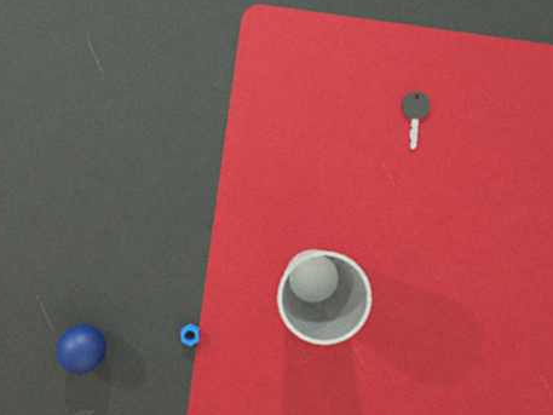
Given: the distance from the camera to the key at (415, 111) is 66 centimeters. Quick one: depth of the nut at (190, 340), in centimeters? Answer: 66.7 centimeters
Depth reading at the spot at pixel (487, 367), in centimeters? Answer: 69.4 centimeters
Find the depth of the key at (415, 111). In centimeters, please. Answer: 66 centimeters
